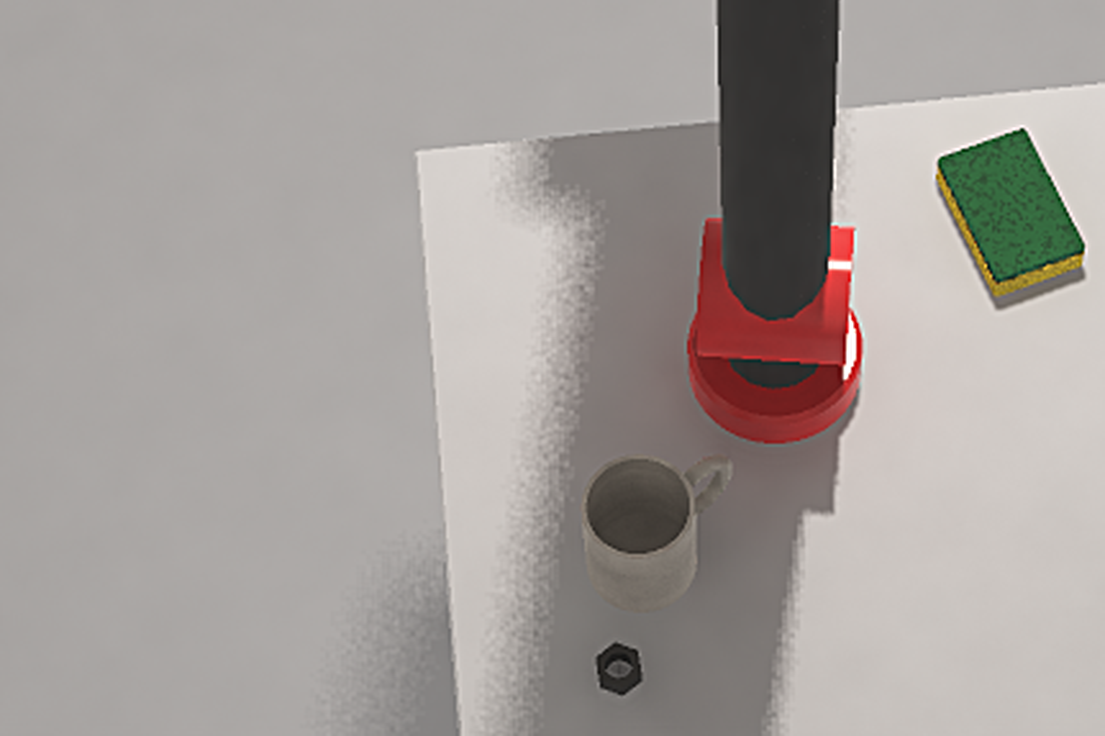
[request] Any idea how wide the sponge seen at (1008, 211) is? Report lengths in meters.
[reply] 0.07 m.
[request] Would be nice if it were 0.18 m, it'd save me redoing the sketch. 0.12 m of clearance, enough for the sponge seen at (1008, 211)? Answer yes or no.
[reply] Yes.
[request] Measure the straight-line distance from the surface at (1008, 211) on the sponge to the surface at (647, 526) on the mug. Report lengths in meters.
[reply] 0.31 m.
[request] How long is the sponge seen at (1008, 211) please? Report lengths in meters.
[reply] 0.1 m.
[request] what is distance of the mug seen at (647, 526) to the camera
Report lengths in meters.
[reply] 2.19 m.
